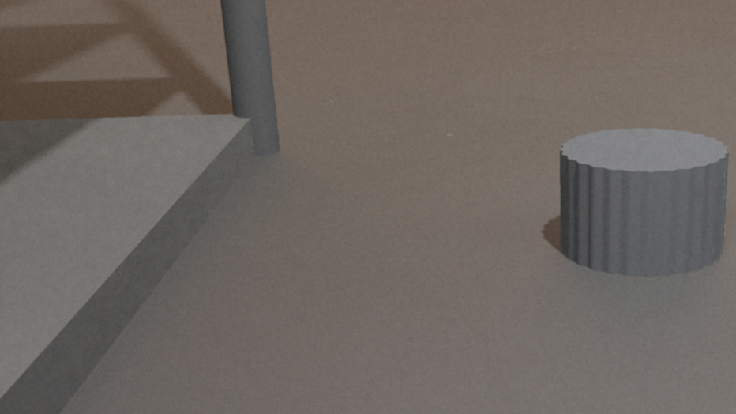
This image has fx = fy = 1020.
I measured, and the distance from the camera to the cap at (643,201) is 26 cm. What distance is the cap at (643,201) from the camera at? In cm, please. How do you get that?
Distance from the camera = 26.0 cm (given)
There's nothing to calculate: the depth is 26.0 cm.
